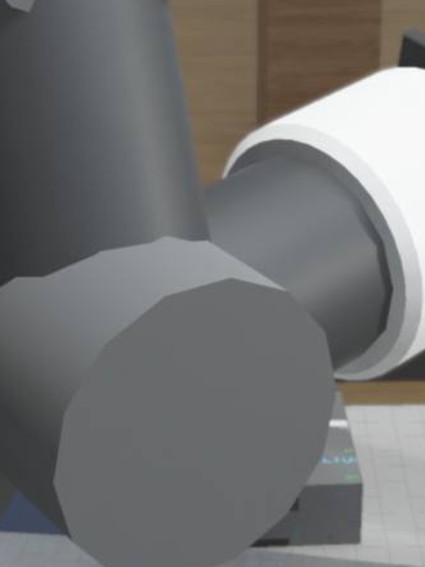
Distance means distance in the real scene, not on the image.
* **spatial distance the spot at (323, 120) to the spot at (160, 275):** 3.6 inches
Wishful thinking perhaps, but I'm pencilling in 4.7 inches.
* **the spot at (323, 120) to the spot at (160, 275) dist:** 3.6 inches
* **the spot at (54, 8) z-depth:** 16.2 inches
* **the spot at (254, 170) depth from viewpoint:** 18.4 inches
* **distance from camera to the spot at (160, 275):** 15.8 inches
